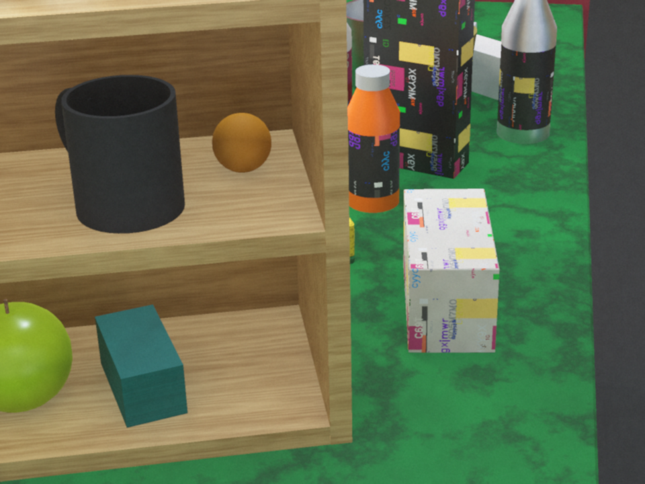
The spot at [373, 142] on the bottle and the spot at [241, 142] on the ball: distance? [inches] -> 12 inches
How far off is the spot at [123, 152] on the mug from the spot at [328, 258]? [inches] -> 5.6 inches
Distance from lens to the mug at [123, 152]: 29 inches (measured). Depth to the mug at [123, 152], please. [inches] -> 29 inches
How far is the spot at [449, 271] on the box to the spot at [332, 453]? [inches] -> 6.3 inches
